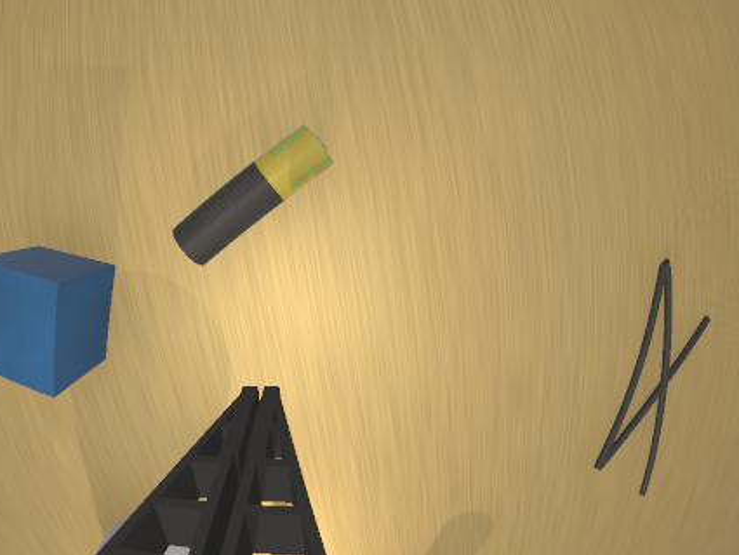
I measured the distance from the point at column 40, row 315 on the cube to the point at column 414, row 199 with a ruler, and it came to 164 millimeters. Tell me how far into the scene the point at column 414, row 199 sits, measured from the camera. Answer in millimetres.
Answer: 185 millimeters
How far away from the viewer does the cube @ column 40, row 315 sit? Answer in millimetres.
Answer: 126 millimeters
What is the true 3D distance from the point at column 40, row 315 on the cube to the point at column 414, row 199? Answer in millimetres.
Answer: 164 millimeters
